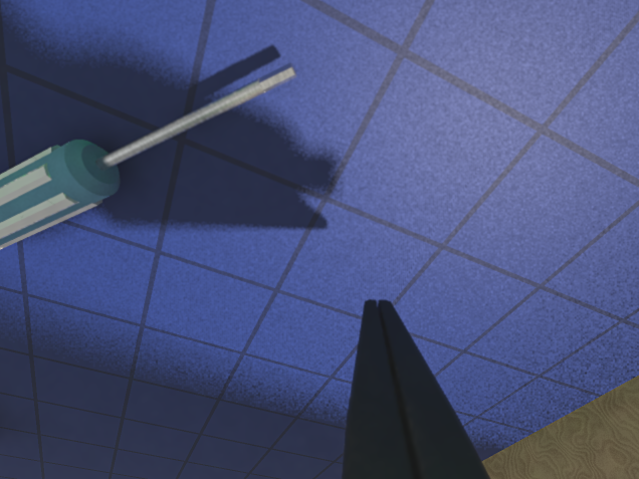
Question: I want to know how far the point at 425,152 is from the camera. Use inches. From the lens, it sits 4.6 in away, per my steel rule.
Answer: 4.6 in

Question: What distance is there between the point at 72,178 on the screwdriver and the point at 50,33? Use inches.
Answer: 1.6 in

